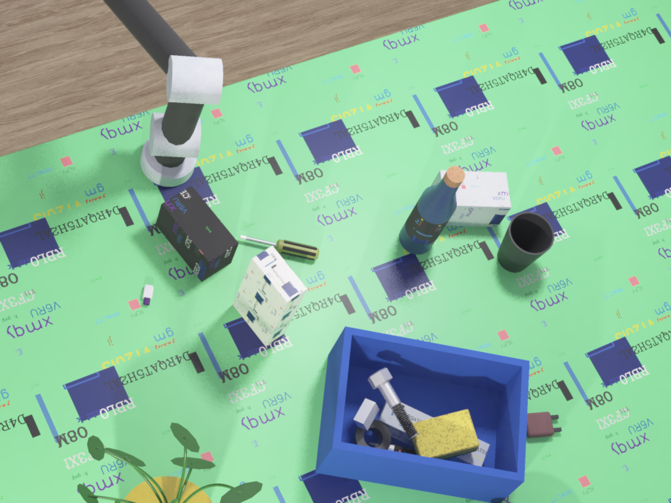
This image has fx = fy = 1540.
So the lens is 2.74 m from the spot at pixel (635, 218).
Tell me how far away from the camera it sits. 2.74 m.
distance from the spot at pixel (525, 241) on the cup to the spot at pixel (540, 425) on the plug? 0.33 m.
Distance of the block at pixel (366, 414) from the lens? 2.38 m.
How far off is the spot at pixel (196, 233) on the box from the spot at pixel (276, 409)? 0.31 m.
